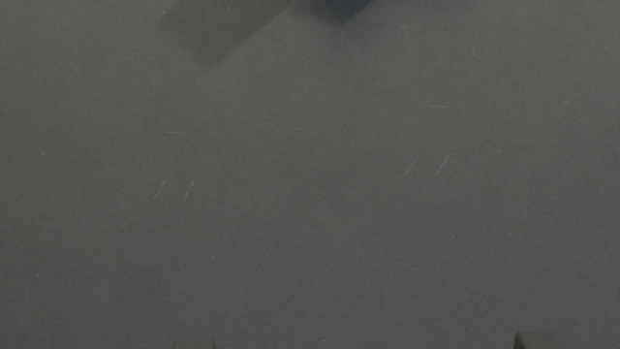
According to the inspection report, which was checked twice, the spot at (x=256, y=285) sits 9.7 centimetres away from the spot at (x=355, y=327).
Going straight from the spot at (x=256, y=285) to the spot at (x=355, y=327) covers 9.7 centimetres.
